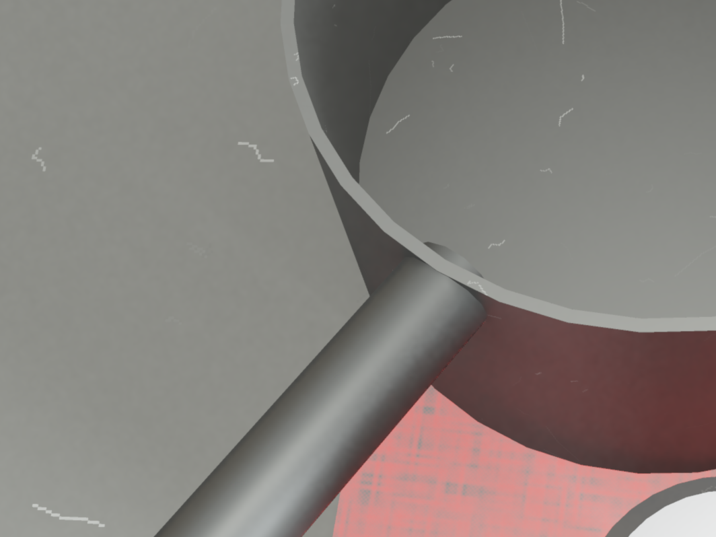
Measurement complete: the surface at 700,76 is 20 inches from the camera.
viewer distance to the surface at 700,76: 20 inches
